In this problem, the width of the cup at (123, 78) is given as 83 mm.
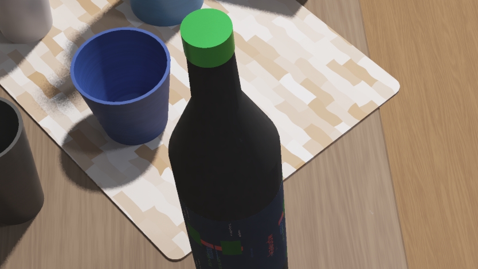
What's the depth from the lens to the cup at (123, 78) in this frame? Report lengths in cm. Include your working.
Real size = 8.3 cm (given)
Opposite edges: (90, 109), (170, 56)
Apparent size = sqrt((170 - 90)**2 + (109 - 56)**2) = 96 px
Focal length ~ 920 px
Distance = focal length * real size / apparent size = 920 * 8.3 / 96 = 79.5 cm
